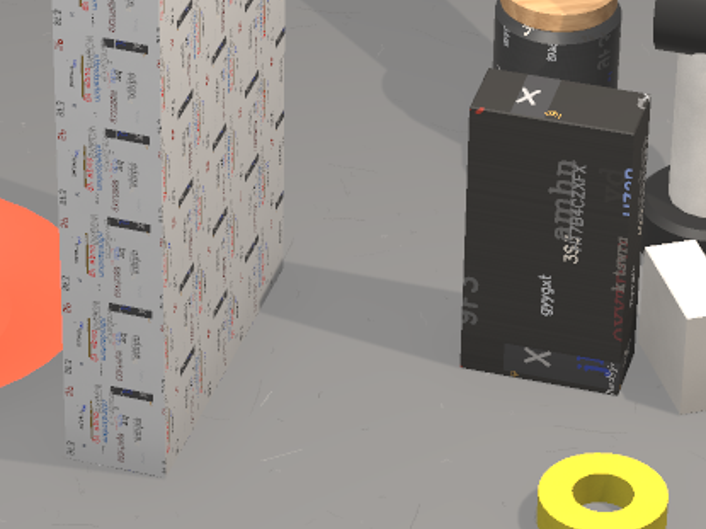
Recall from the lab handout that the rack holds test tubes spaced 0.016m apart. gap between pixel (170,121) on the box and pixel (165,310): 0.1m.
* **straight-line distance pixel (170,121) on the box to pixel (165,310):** 0.1m
